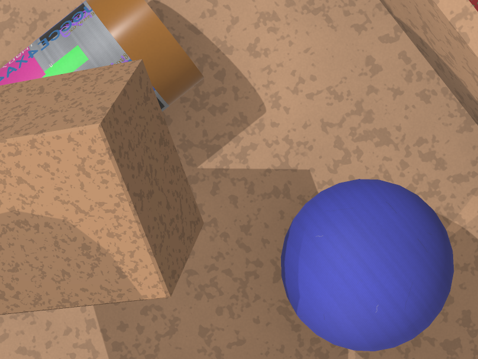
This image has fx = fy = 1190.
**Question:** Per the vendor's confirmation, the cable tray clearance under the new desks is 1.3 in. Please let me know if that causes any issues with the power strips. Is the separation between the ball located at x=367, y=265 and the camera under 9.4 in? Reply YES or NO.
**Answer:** NO

